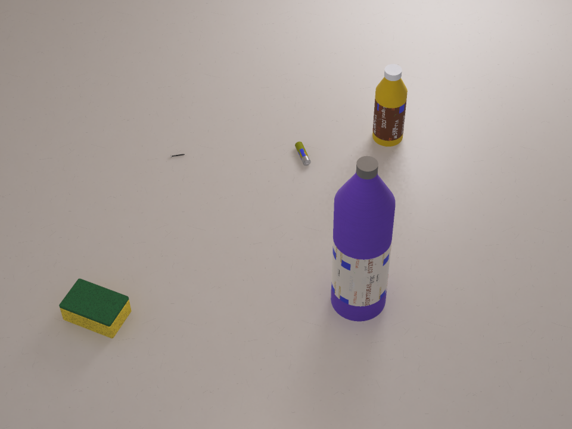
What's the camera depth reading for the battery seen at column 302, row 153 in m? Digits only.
1.85
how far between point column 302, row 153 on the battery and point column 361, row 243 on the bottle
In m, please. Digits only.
0.41
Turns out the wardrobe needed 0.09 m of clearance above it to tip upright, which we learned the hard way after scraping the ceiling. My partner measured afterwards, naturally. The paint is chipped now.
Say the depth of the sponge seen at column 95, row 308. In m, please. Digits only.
1.59
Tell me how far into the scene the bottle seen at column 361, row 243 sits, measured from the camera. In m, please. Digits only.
1.47
